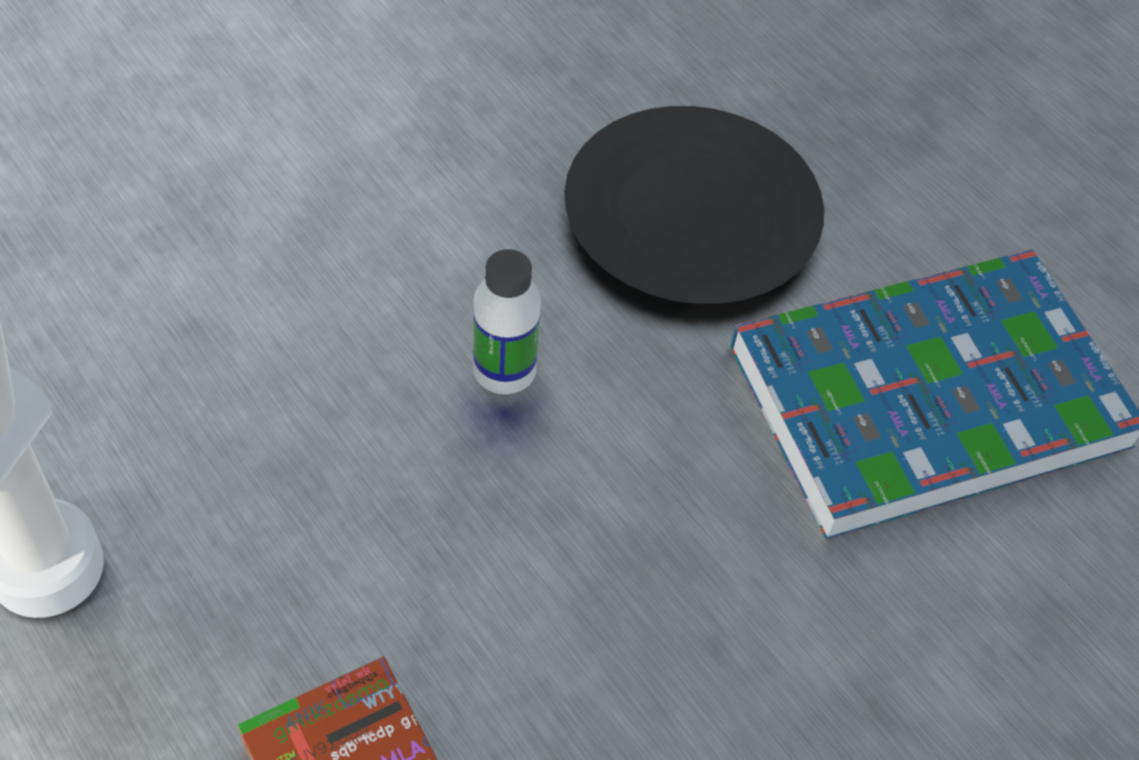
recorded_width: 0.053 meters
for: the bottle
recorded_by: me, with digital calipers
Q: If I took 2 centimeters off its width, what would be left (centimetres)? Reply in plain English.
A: It works out to 3.3 centimeters.
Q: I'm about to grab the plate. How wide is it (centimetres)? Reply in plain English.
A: 24.3 centimeters wide.
